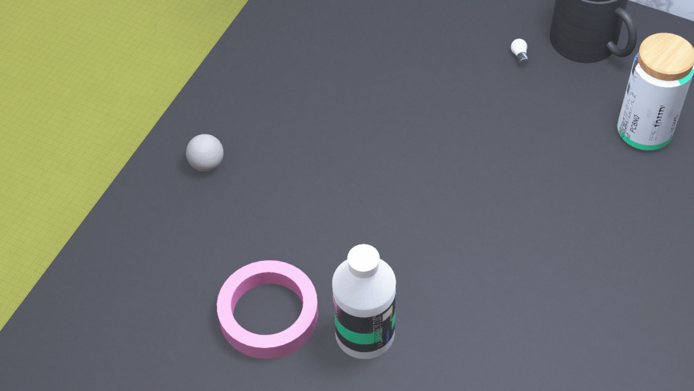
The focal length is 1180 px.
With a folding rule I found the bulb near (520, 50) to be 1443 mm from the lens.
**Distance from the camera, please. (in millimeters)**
1443 mm

